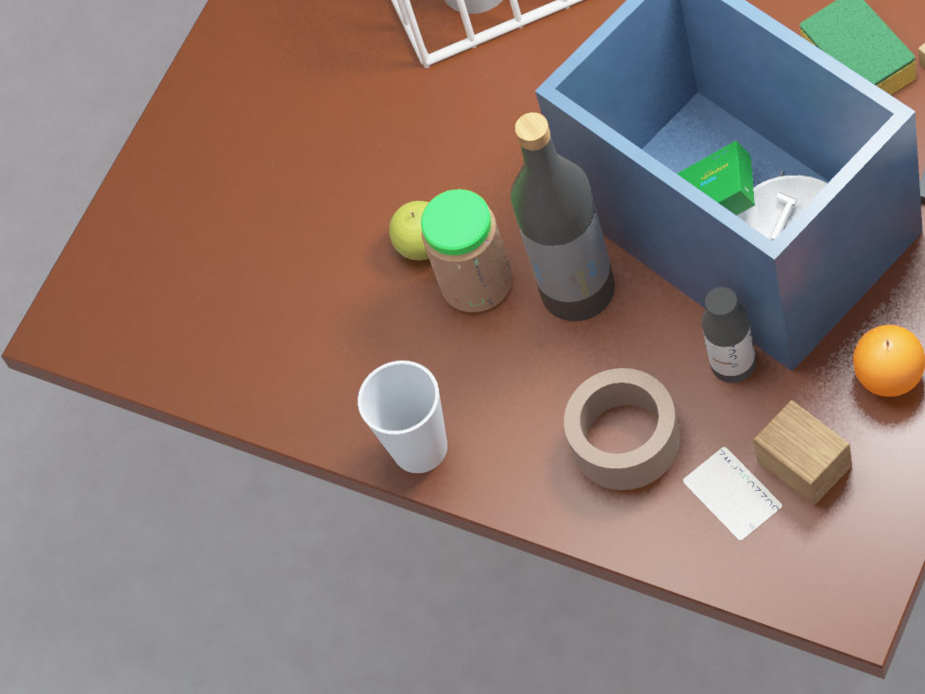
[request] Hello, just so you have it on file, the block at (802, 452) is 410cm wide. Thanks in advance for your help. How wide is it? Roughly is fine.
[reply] 410cm can't be right. It looks like about 8cm.
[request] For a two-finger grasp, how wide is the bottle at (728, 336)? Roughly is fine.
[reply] 4cm
